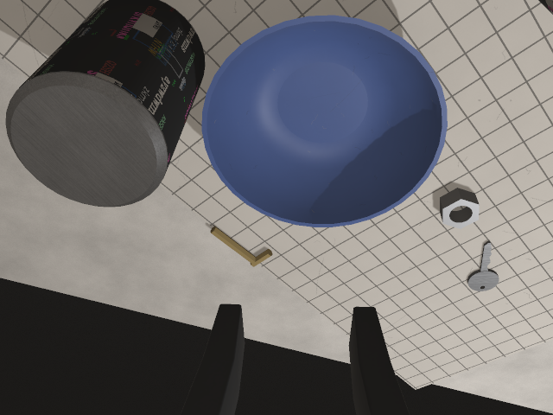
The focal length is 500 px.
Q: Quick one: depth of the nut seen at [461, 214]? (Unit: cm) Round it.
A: 38
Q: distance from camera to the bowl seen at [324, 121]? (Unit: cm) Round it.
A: 34
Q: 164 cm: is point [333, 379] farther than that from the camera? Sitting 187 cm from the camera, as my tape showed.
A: Yep.
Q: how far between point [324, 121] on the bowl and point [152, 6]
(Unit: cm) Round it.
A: 13
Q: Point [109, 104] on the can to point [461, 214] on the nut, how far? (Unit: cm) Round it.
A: 27
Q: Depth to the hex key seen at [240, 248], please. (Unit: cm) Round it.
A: 42
